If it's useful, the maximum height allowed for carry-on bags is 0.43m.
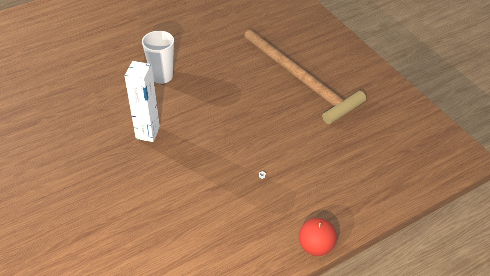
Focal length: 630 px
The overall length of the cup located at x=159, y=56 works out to 0.12m.
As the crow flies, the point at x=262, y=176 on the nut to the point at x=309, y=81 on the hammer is 0.29m.
